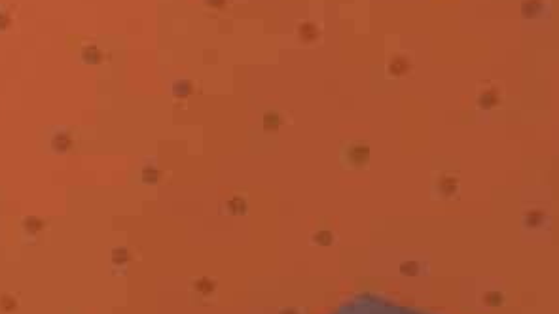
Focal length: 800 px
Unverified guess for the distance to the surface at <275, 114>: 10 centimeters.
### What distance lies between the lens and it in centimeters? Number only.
11.8

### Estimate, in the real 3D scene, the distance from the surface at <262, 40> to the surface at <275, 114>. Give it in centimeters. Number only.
1.1

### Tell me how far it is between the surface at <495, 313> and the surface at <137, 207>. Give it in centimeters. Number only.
5.8

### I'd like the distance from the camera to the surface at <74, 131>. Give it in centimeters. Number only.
11.7

